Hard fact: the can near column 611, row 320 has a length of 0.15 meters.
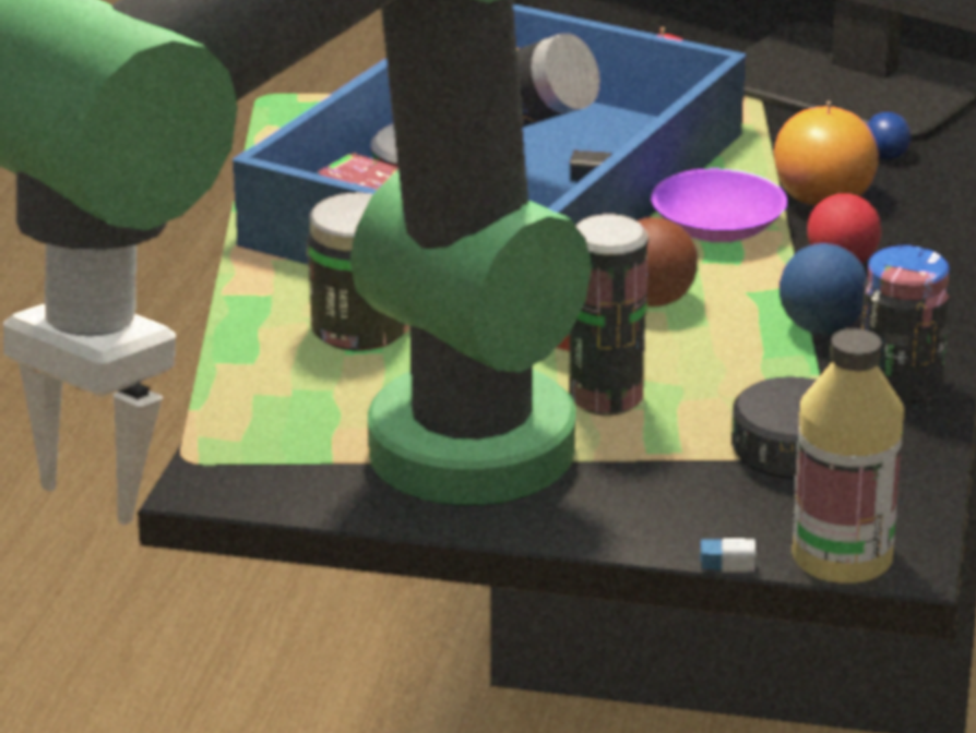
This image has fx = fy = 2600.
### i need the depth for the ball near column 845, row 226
Approximately 2.14 meters

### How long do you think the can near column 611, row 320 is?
0.15 meters

